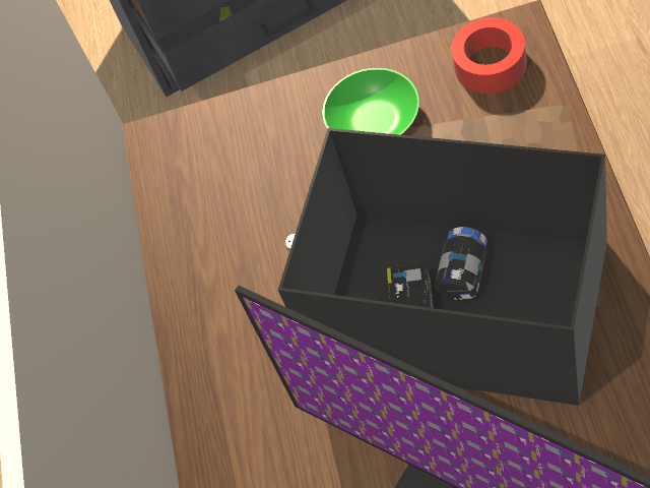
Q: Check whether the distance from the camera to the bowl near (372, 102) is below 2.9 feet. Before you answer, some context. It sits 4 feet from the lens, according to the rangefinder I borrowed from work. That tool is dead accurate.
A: No.
